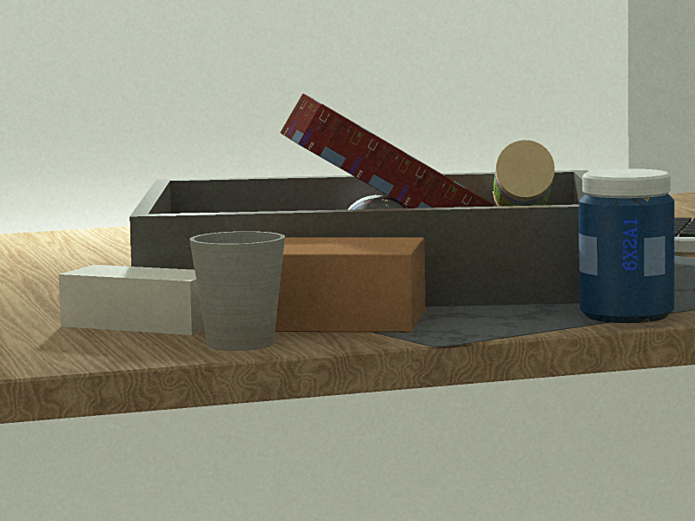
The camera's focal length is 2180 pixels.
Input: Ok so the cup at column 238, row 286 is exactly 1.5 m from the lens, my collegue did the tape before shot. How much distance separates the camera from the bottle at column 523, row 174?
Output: Around 1.8 m
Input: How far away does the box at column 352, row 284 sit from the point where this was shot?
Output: Around 1.6 m
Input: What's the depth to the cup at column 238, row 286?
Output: 1.5 m
